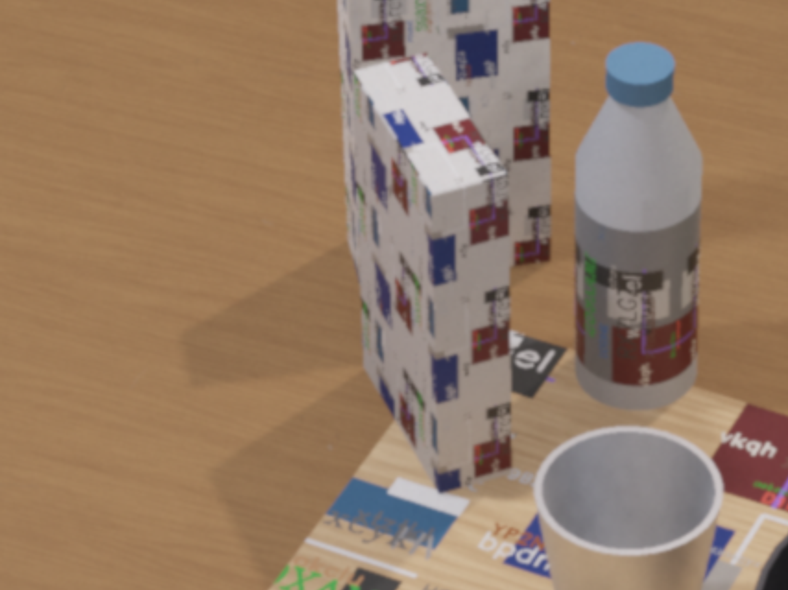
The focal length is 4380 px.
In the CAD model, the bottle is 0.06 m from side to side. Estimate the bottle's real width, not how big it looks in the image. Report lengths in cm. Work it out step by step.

Real size = 6.0 cm (given)
No estimate is needed, so the answer is 6.0 cm.
